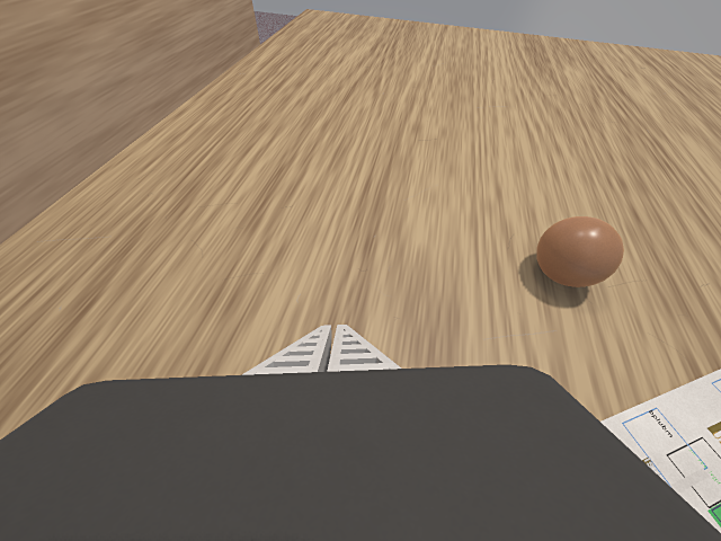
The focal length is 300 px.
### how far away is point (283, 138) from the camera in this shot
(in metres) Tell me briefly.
0.287 m from the camera.

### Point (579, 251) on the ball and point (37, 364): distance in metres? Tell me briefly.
Close to 0.289 m.

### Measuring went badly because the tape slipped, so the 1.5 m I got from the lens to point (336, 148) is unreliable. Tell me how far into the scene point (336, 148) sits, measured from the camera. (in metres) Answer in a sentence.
It's 0.28 m away.

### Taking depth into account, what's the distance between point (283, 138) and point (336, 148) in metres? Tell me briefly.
approx 0.053 m

